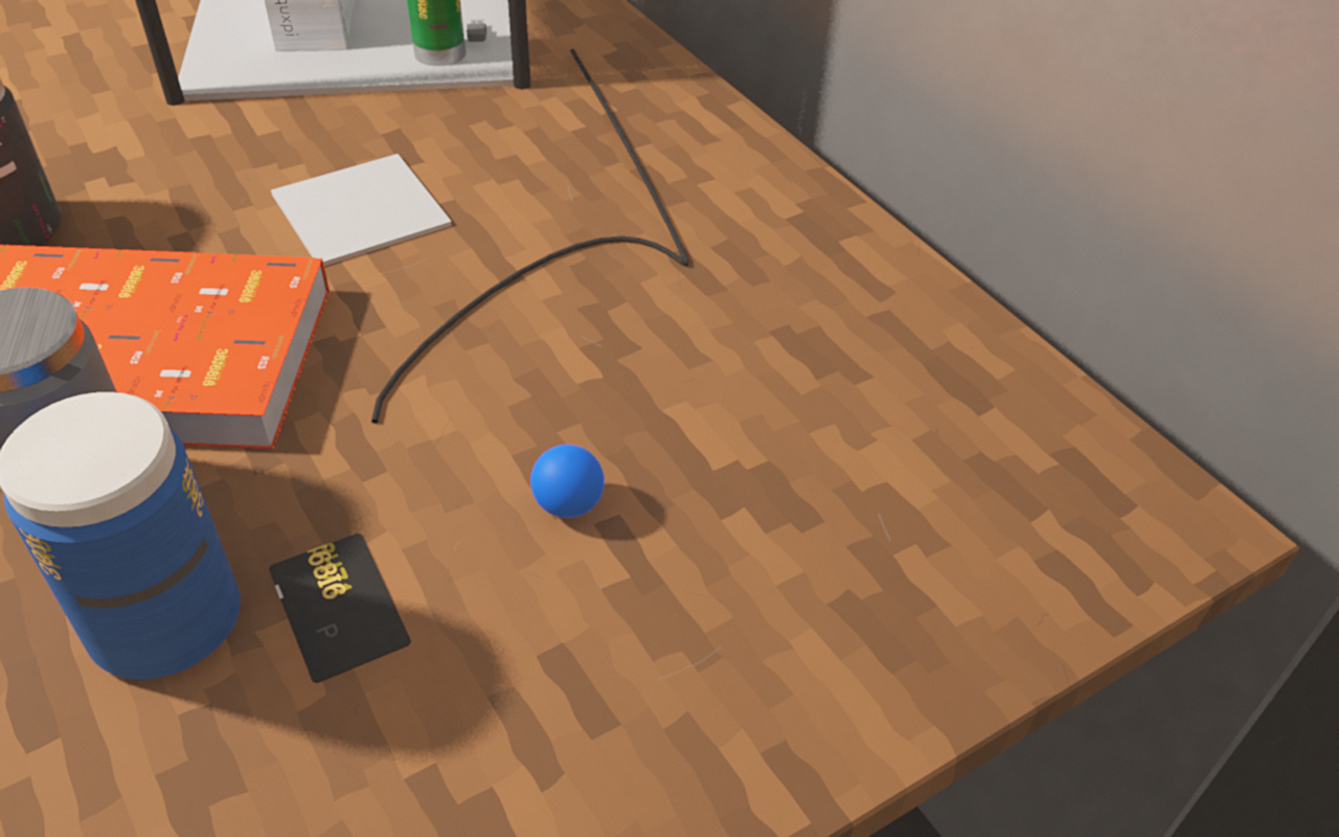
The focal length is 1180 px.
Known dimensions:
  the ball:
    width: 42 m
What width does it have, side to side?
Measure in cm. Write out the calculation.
42 m can't be right, so I'll go by the picture.
Depth ≈ 67.4 cm
Opposite edges: (530, 481), (604, 481)
Span in the image = 604 - 530 = 74 px
Physical span = depth × span in the image / focal length = 67.4 × 74 / 1180 = 4.2 cm
